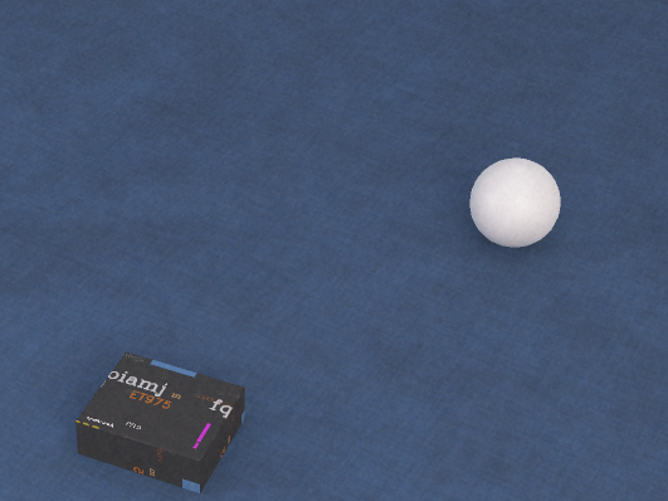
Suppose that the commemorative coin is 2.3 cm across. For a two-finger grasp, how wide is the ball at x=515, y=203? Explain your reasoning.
Distance from the camera ≈ 107.0 cm
Opposite edges: (483, 234), (546, 171)
Apparent span = √((546 - 483)² + (234 - 171)²) = 89 px
Focal length ≈ 1450 px
Actual span = distance from the camera · apparent span / focal length = 107.0 · 89 / 1450 = 6.6 cm
